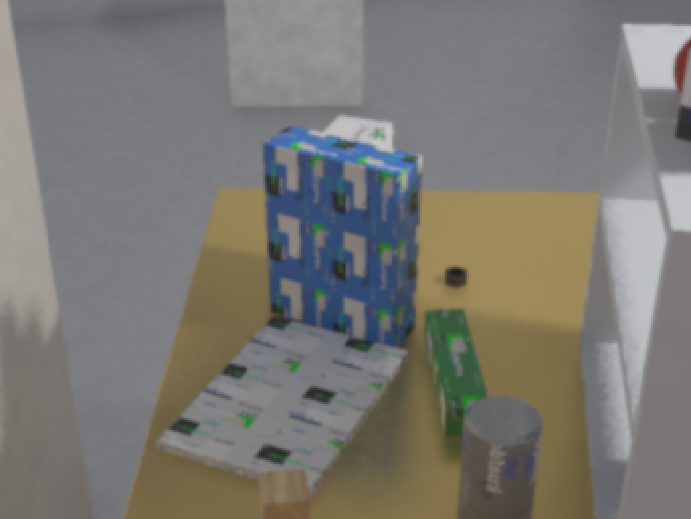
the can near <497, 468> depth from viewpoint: 956 millimetres
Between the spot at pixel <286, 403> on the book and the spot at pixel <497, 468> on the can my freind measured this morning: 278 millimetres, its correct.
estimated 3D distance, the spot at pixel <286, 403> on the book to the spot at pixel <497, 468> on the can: 278 millimetres
